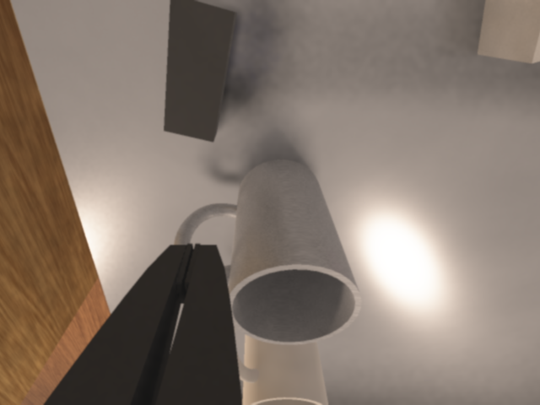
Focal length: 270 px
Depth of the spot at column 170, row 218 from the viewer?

about 9 inches

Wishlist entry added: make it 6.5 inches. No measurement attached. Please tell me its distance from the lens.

about 9 inches

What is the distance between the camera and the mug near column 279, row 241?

about 5.1 inches

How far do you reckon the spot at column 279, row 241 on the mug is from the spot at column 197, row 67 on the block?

about 4.2 inches

